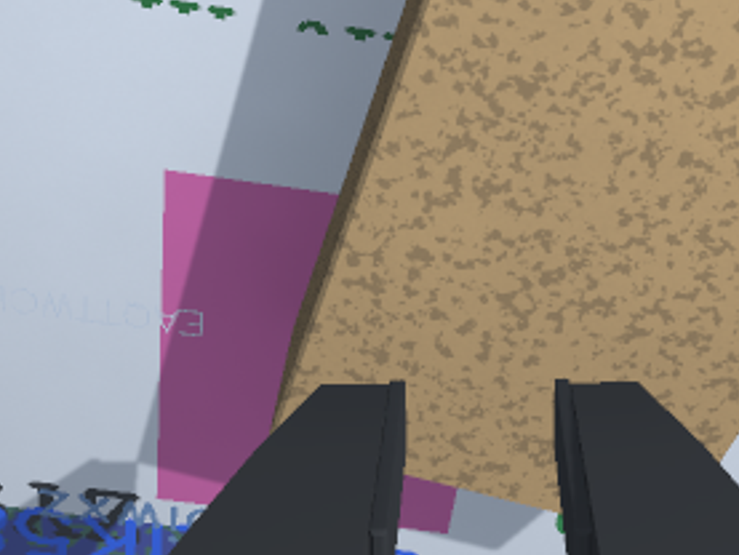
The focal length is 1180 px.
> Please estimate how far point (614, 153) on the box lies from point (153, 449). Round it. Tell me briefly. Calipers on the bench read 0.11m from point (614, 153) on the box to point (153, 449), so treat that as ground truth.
That's given as 0.11m.
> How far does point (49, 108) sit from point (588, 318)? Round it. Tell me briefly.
Straight line: 0.08m.
